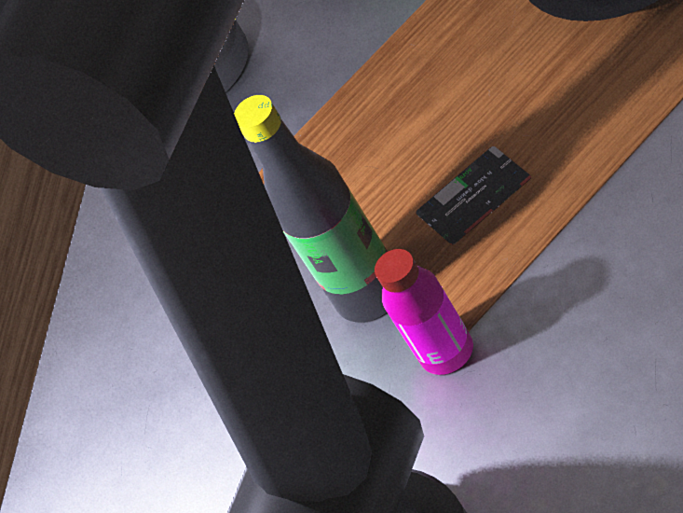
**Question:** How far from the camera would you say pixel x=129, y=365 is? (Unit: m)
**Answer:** 1.767 m.

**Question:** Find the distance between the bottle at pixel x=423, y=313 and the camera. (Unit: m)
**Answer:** 1.577 m.

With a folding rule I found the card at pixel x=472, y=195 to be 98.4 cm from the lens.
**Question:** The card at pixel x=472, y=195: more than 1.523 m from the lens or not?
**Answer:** No.

